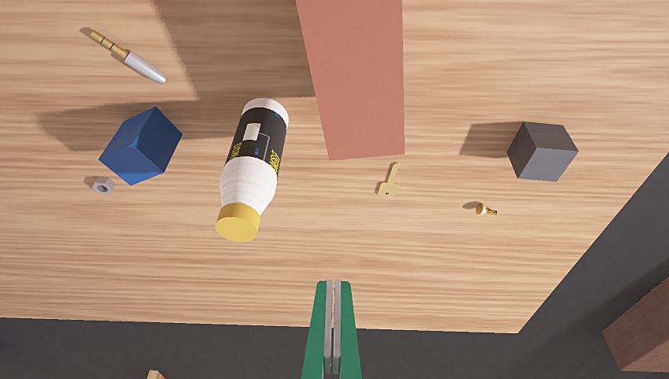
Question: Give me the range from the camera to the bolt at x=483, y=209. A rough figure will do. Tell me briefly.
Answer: About 17 inches from the camera.

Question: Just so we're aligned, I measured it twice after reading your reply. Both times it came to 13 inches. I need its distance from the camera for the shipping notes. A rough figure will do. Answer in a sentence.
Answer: It's 13 inches away.

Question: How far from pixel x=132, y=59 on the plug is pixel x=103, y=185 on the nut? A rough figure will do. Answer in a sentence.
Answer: I get 5 inches.

